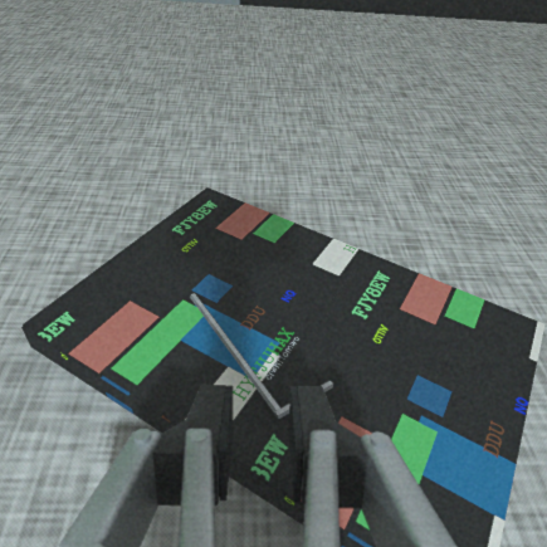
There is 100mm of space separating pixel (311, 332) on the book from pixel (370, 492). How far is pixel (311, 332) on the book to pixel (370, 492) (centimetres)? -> 10 cm.
